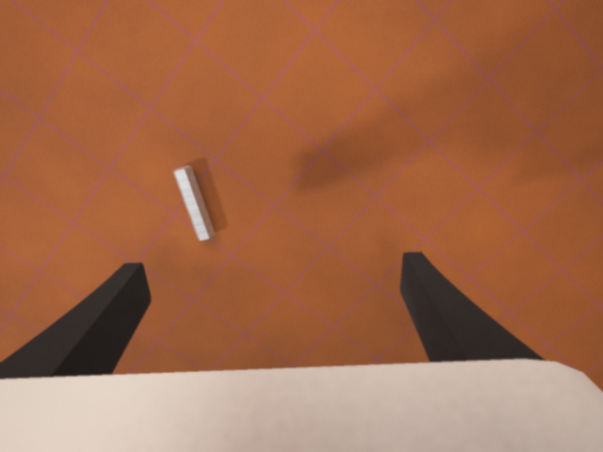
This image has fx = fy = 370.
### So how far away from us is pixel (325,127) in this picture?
Roughly 16.4 cm

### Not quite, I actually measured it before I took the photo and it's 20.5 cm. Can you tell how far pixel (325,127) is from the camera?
20.5 cm

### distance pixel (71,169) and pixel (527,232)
Roughly 27.2 cm

